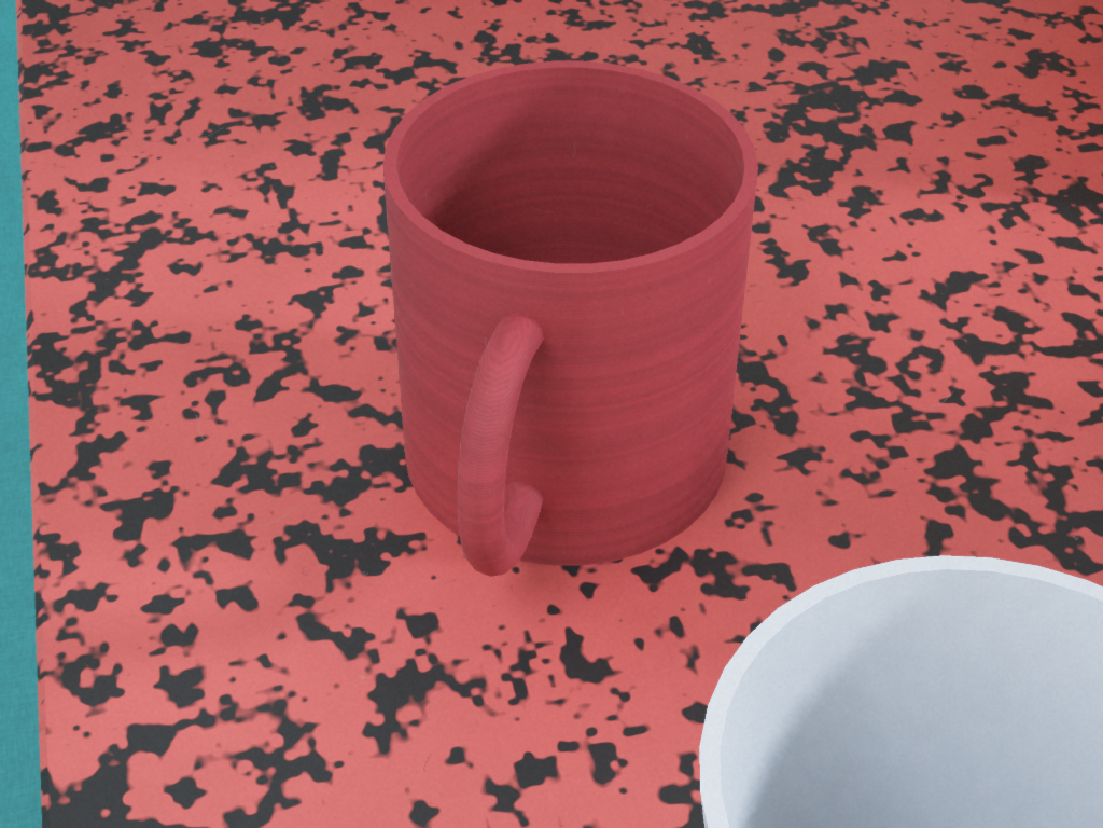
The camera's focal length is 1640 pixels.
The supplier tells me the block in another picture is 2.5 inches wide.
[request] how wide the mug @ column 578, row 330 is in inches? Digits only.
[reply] 3.2
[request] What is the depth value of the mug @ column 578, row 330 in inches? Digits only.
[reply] 13.7
